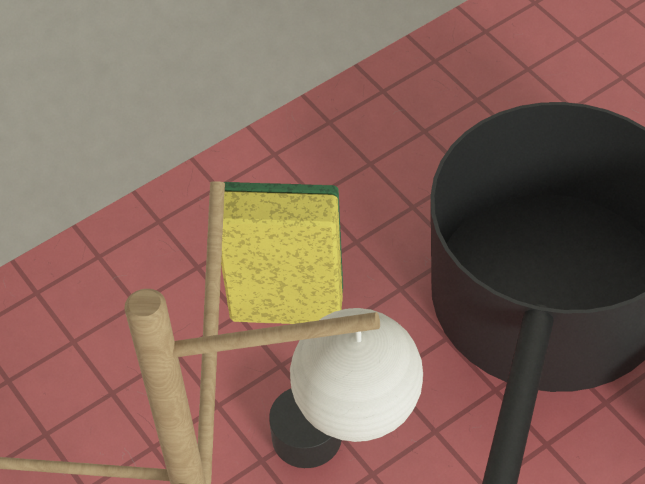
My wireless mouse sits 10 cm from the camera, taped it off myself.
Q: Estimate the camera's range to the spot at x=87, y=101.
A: 252.2 cm
